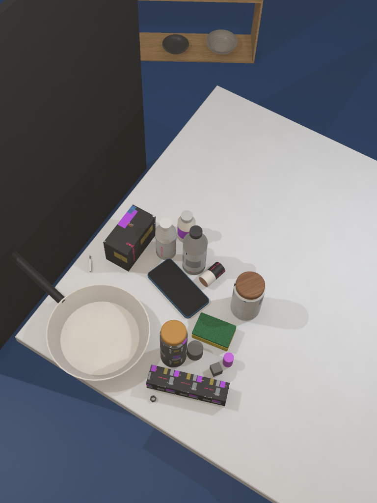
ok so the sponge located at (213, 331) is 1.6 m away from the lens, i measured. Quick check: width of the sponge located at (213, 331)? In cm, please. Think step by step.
Depth = 160.0 cm (from the question)
Endpoints: (208, 343), (218, 319)
Size in pixels = sqrt((218 - 208)^2 + (343 - 319)^2) = 26 px
Focal length: about 660 px
Real size = depth * size in pixels / focal length = 160.0 * 26 / 660 = 6.3 cm
